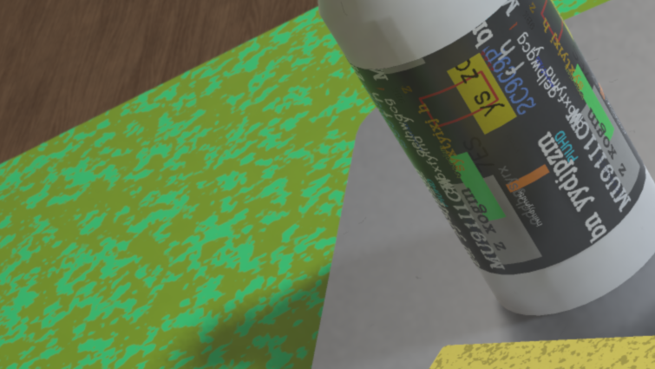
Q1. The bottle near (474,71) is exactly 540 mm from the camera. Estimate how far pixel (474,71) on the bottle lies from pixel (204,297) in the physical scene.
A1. 198 mm.

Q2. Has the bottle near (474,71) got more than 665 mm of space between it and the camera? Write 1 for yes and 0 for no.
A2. 0

